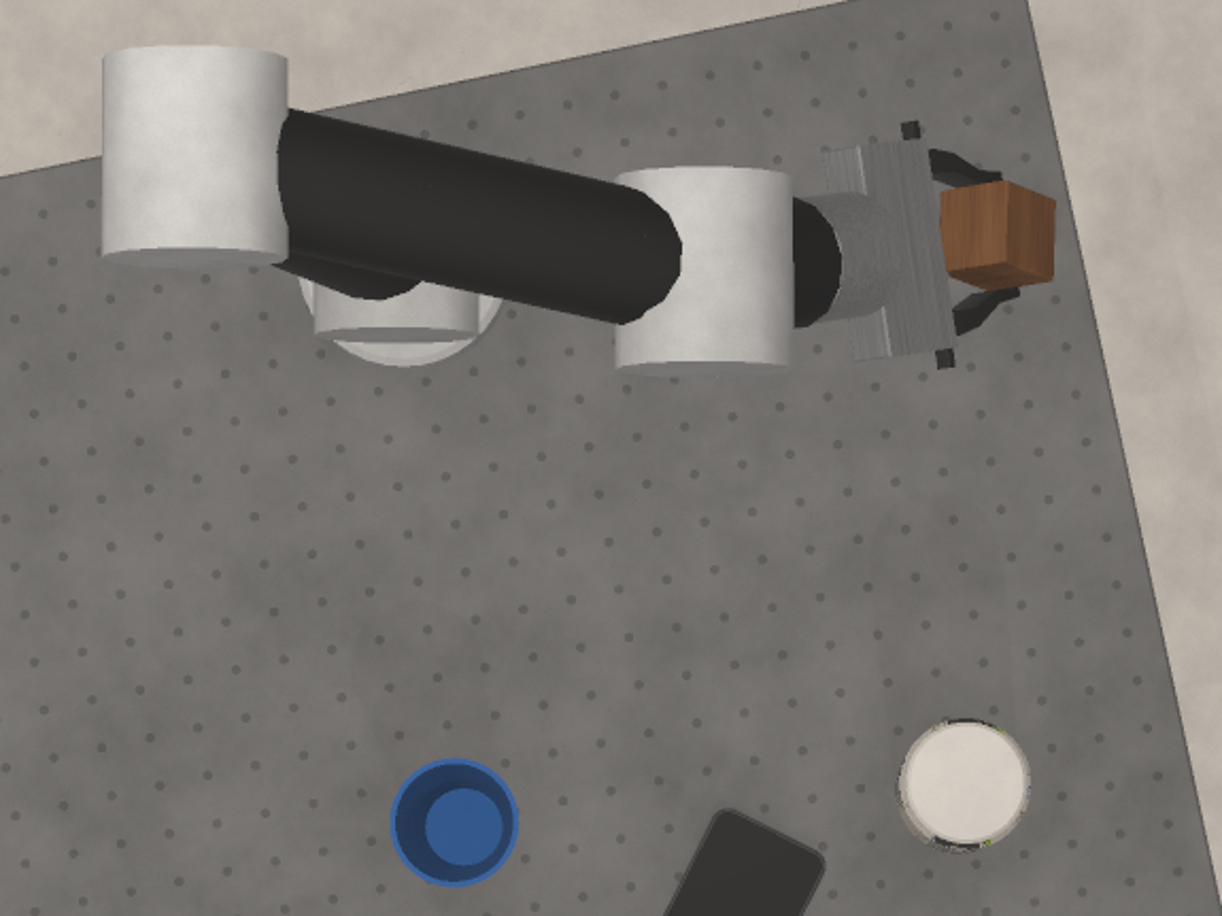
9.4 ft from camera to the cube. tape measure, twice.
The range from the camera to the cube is 9.4 ft.
